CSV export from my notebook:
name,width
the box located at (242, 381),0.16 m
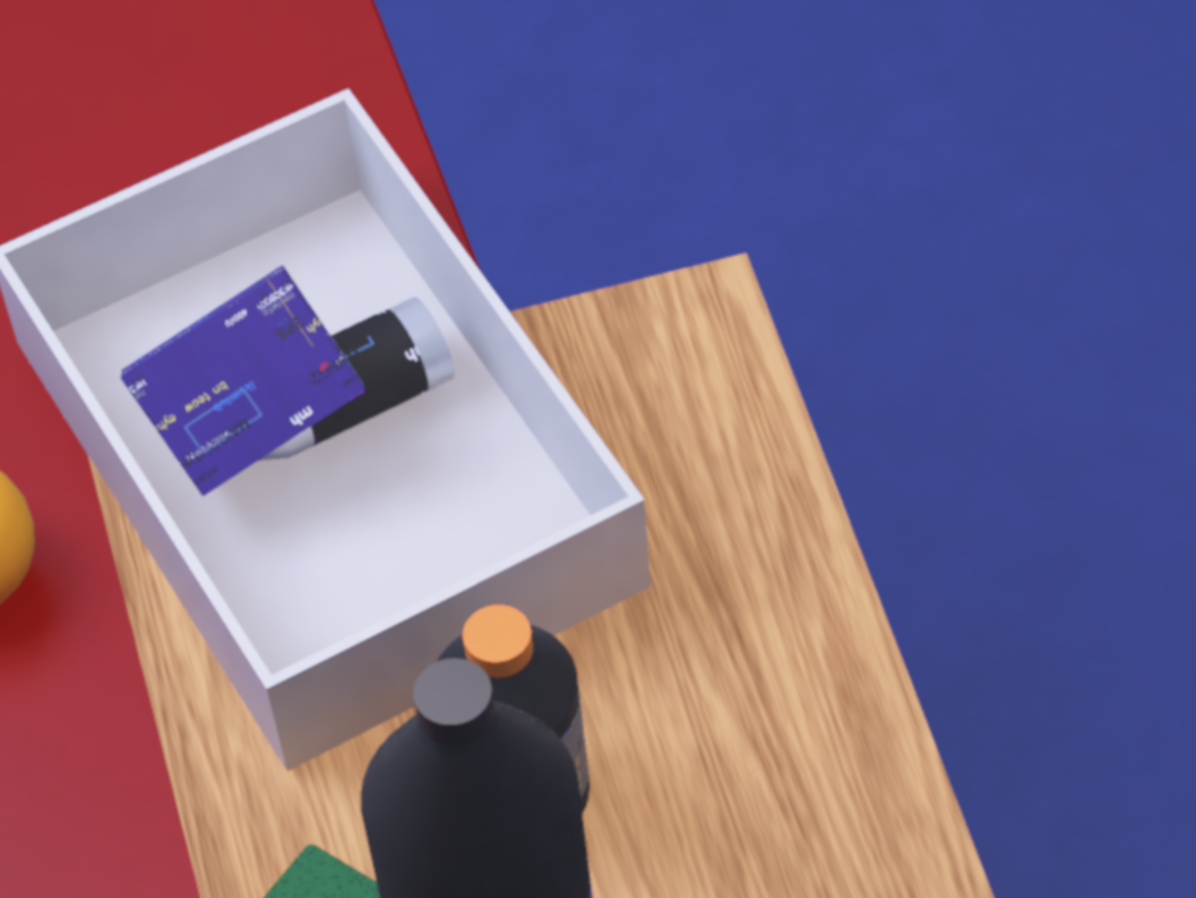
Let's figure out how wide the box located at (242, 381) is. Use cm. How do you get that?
Real size = 16.0 cm (as stated)
So the width is 16.0 cm.
